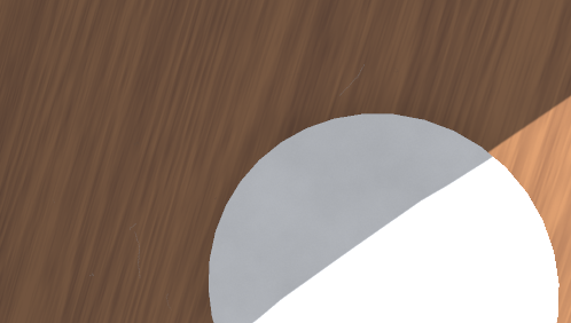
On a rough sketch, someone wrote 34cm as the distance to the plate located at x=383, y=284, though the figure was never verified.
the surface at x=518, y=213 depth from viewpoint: 36.3cm
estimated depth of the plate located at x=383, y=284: 38.6cm
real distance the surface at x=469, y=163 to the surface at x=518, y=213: 3.6cm
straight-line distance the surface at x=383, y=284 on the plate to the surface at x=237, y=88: 14.4cm
